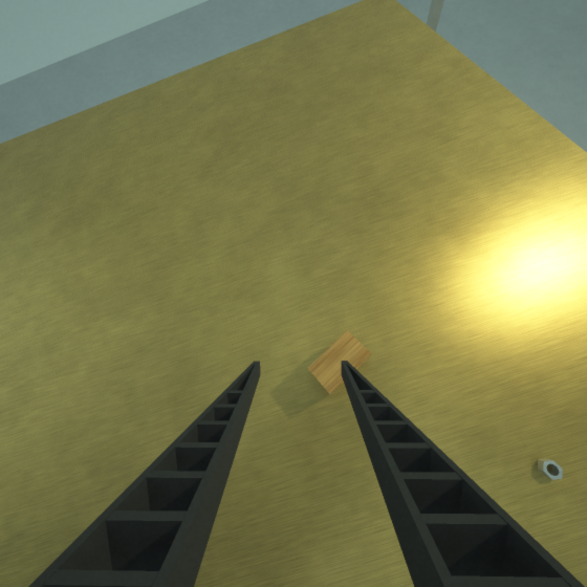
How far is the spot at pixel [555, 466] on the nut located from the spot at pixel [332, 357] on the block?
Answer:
Roughly 0.203 m.
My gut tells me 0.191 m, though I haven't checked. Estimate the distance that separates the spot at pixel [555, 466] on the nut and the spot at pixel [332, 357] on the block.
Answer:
Just about 0.203 m.
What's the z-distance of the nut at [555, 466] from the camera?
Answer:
About 0.204 m.
